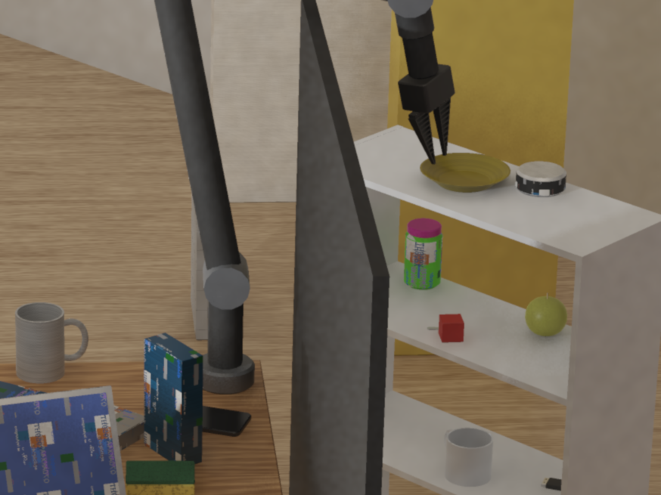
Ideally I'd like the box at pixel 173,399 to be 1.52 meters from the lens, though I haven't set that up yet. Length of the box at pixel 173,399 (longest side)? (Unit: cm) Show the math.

Depth ≈ 454.8 cm
Endpoints: (172, 460), (174, 337)
Apparent span = √((174 − 172)² + (460 − 337)²) = 123 px
Focal length ≈ 3160 px
Actual span = depth × apparent span / focal length = 454.8 × 123 / 3160 = 17.7 cm
